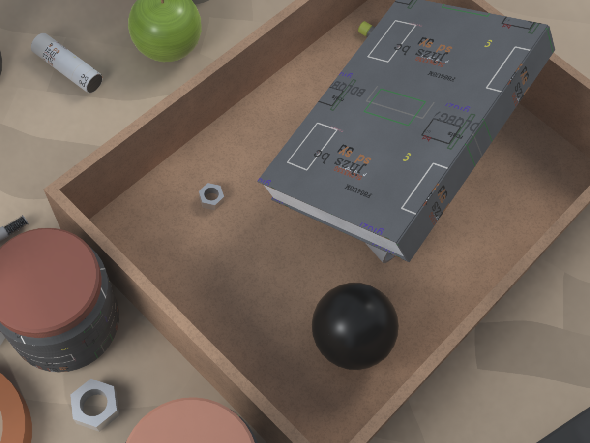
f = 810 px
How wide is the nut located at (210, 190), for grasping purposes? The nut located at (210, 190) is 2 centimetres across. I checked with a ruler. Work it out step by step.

Real size = 2.0 cm (given)
So the width is 2.0 cm.
